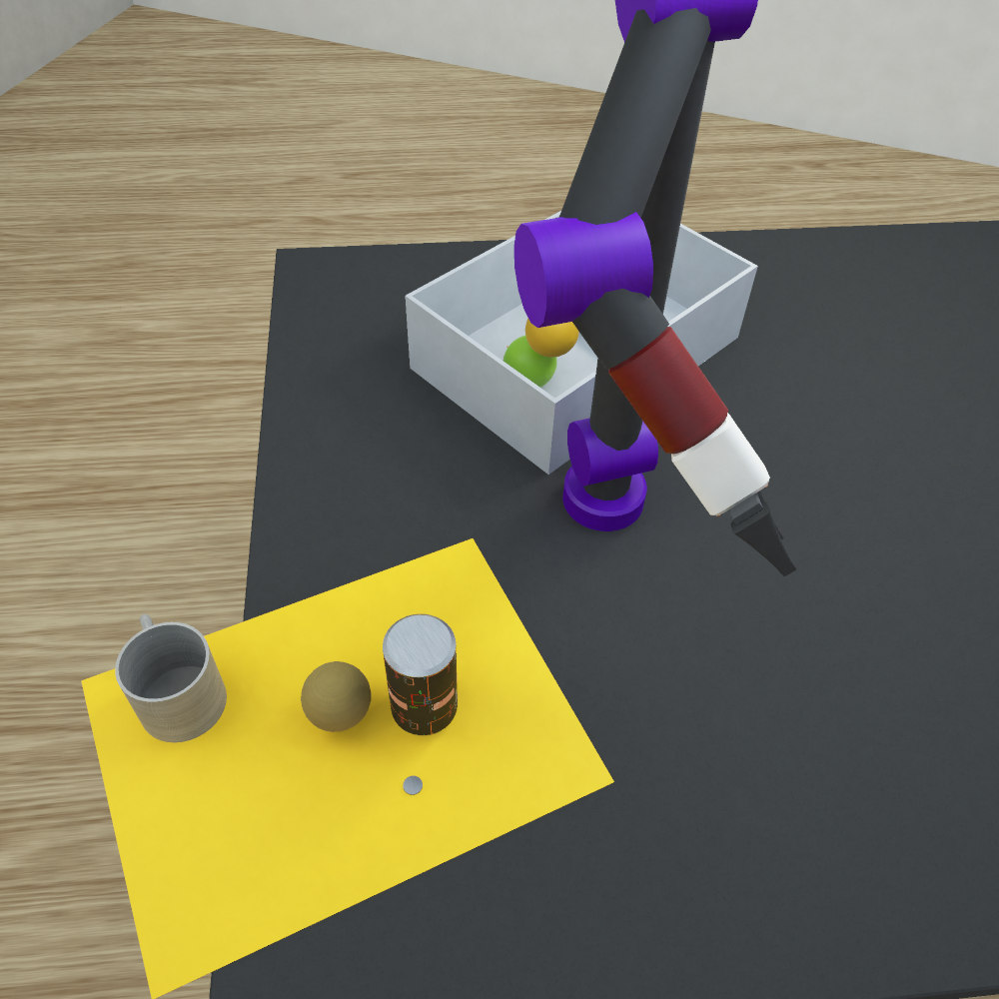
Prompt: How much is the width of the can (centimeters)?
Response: 6.2 centimetres

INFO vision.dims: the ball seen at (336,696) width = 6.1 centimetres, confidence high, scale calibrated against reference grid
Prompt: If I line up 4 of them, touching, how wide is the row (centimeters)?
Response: 24.4 centimetres

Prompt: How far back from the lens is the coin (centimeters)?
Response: 83.9 centimetres

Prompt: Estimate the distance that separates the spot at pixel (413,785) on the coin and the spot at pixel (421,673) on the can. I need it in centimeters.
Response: 12.3 centimetres

